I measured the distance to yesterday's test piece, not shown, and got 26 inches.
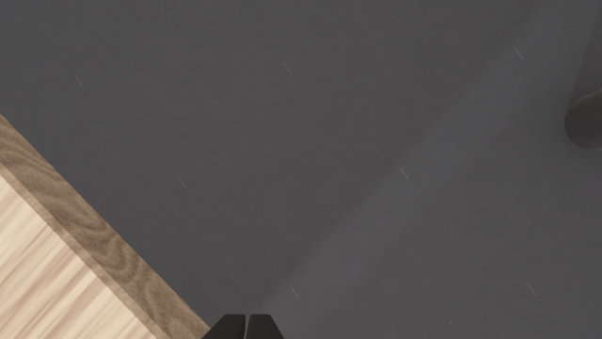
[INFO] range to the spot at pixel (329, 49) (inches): 33
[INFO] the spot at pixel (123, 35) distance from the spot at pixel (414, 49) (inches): 20
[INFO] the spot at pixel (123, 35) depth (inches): 34
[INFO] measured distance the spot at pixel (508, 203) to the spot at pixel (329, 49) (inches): 15
